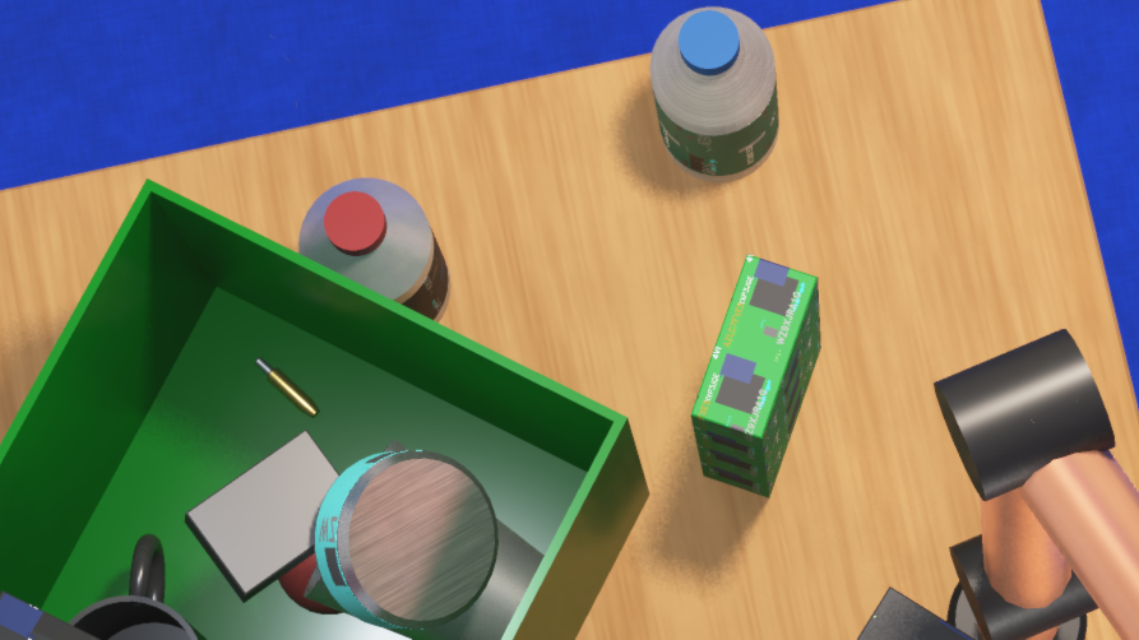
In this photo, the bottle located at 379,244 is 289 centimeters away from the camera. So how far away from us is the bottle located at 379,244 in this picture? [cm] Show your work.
Distance from the camera ≈ 289.0 cm (from the question)
There's nothing to calculate: the depth is 289.0 cm.
